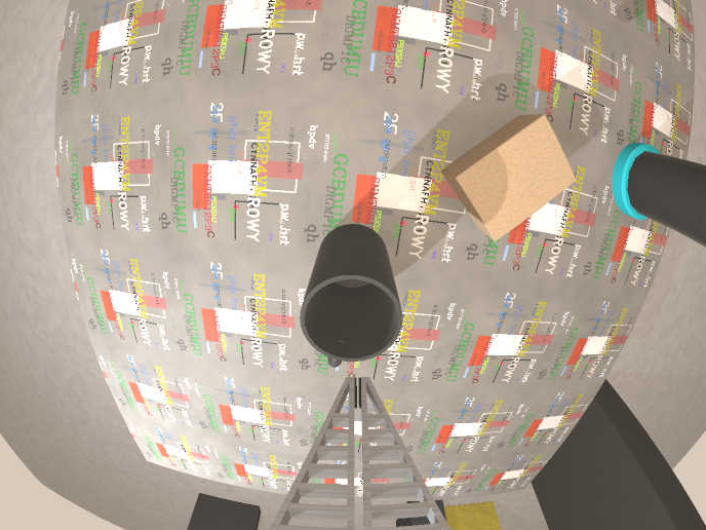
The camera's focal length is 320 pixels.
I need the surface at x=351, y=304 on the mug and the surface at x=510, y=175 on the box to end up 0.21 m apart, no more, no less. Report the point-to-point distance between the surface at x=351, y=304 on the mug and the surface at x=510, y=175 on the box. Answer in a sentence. The direct distance between the surface at x=351, y=304 on the mug and the surface at x=510, y=175 on the box works out to 0.18 m.
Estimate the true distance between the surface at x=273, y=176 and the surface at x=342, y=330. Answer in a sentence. From the surface at x=273, y=176 to the surface at x=342, y=330 it is 0.15 m.
